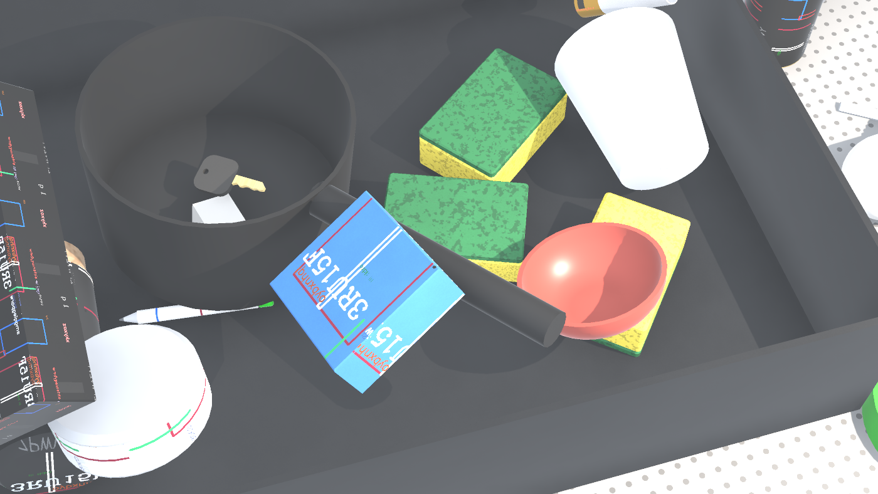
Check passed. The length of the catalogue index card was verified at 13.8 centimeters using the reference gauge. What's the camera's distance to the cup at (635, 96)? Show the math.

Physical size ≈ 11.8 cm
Edges: (605, 15), (654, 188)
Size in the image = √((654 − 605)² + (188 − 15)²) = 180 px
Focal length ≈ 1210 px
Depth = focal length × physical size ÷ size in the image = 1210 × 11.8 ÷ 180 = 79.3 cm
